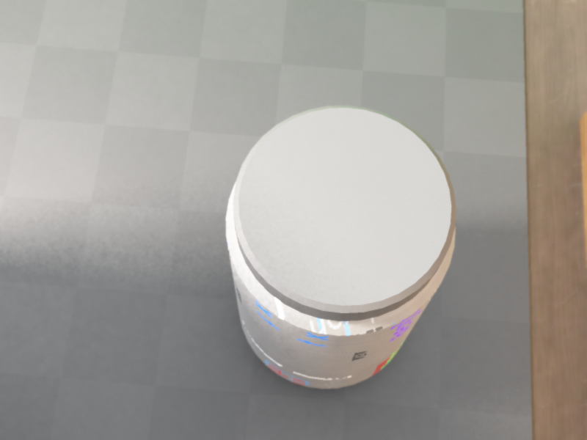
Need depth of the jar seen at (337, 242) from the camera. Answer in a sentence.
It's 11 inches away.
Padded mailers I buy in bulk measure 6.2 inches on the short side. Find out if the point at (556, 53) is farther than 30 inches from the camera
yes
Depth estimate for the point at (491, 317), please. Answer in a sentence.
Its depth is about 16 inches.
